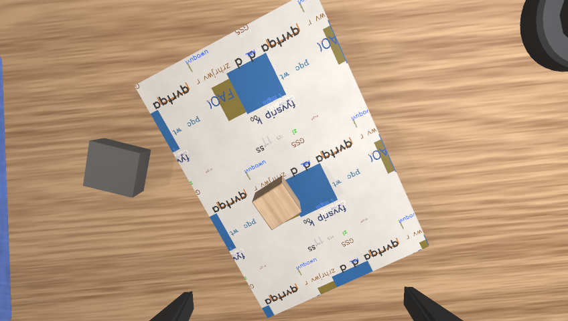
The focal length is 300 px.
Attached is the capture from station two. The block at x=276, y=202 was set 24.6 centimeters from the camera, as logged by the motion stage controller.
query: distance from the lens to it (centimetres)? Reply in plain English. It's 24.6 centimeters away.
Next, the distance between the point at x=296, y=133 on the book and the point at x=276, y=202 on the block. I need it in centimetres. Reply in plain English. It comes to 6.4 centimeters.
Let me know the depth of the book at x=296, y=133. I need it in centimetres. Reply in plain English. 26.5 centimeters from the camera.
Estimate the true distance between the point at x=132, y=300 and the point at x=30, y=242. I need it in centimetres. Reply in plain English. It comes to 11.6 centimeters.
